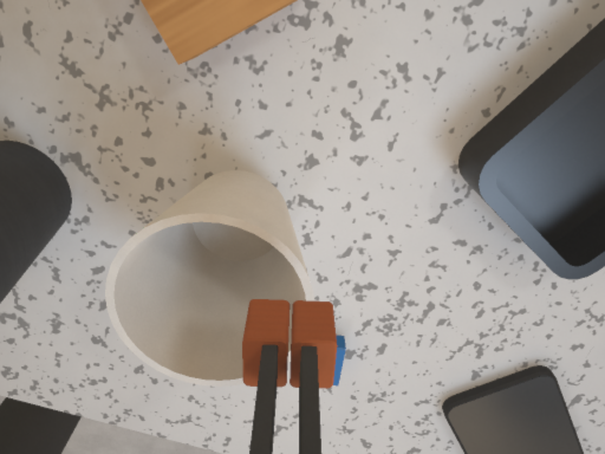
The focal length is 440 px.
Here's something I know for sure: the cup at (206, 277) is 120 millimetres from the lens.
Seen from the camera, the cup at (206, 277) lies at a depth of 120 millimetres.
